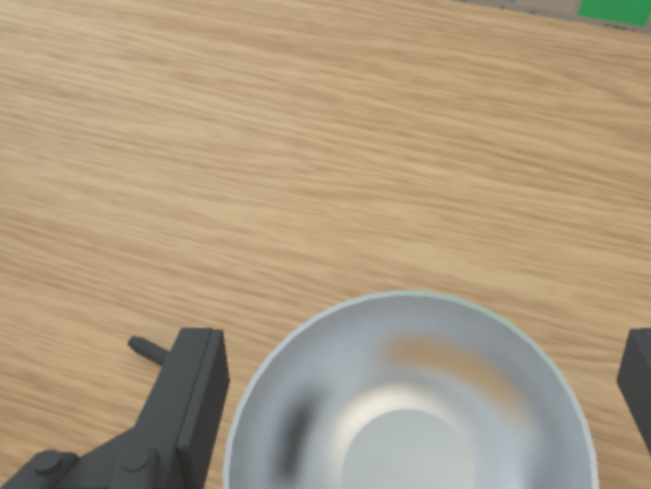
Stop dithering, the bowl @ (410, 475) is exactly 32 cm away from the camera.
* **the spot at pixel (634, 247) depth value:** 36 cm
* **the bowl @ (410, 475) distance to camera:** 32 cm
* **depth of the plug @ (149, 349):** 36 cm
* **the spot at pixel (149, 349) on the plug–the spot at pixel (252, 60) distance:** 20 cm
